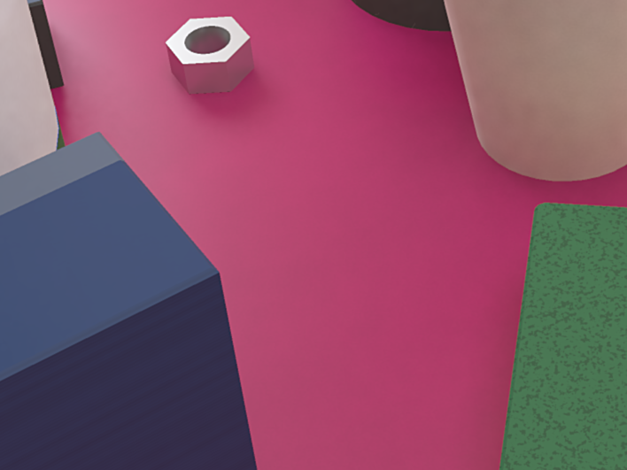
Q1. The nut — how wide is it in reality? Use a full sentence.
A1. The span of the nut from edge to edge is 29 mm.

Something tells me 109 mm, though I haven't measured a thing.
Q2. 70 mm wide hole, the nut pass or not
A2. Yes.

